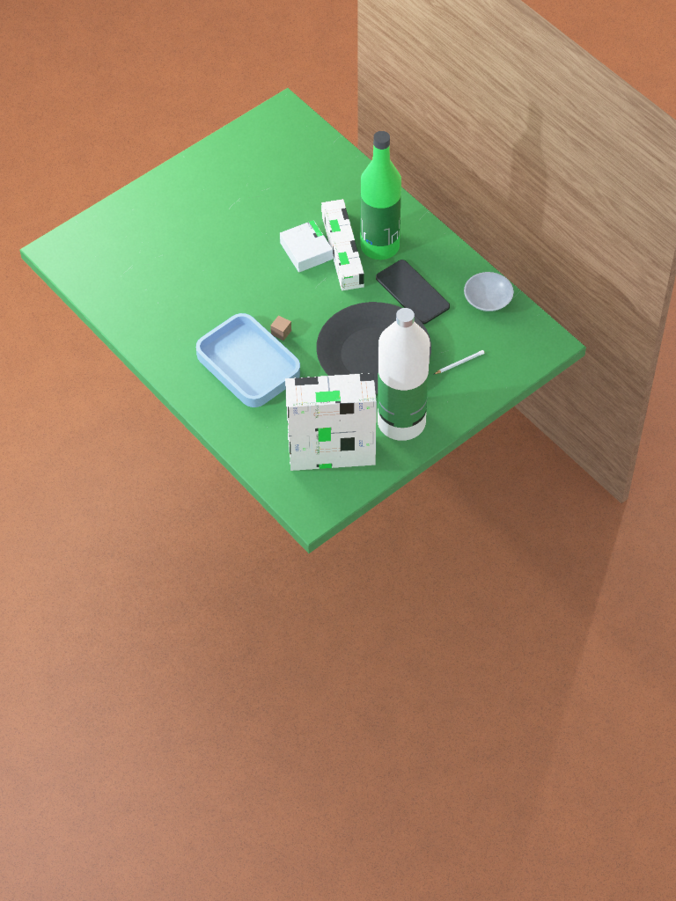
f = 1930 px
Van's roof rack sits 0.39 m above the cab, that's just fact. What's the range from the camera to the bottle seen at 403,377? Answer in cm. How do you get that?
Real size ≈ 8.6 cm
Opposite edges: (379, 373), (428, 374)
Size in pixels = √((428 - 379)² + (374 - 373)²) = 49 px
Depth = focal length × real size / size in pixels = 1930 × 8.6 / 49 = 338.7 cm
